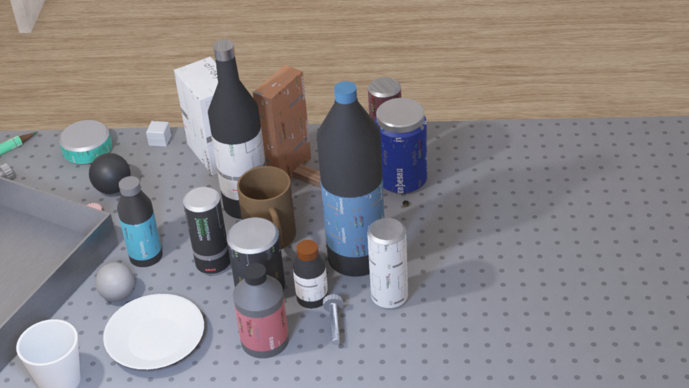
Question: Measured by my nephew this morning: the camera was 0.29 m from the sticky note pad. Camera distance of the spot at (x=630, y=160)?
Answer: approximately 1.87 m

